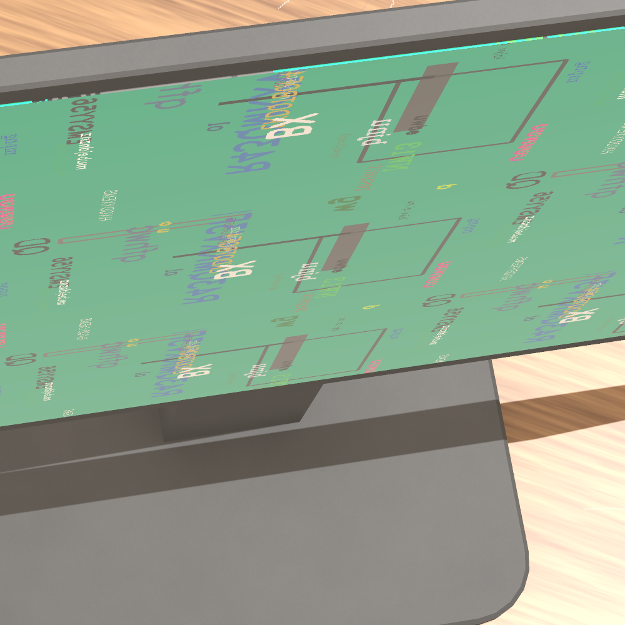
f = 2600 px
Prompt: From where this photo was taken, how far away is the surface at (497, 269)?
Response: approximately 0.785 m

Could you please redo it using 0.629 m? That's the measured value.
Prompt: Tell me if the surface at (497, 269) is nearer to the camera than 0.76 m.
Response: yes

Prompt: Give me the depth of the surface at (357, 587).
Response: approximately 0.82 m

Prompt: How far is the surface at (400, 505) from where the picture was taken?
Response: approximately 0.828 m

